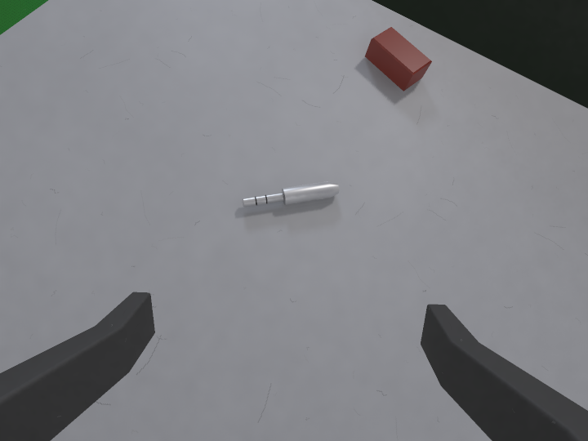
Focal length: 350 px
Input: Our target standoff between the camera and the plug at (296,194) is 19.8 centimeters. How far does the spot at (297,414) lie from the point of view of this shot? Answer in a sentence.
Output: The camera sees the spot at (297,414) at a depth of 20.8 centimeters.
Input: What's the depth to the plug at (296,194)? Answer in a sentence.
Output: The range from the camera to the plug at (296,194) is 24.9 centimeters.
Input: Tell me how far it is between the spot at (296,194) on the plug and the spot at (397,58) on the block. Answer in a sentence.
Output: The direct distance between the spot at (296,194) on the plug and the spot at (397,58) on the block works out to 15.5 centimeters.
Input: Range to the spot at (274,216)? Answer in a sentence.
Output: Seen from the camera, the spot at (274,216) lies at a depth of 25.3 centimeters.
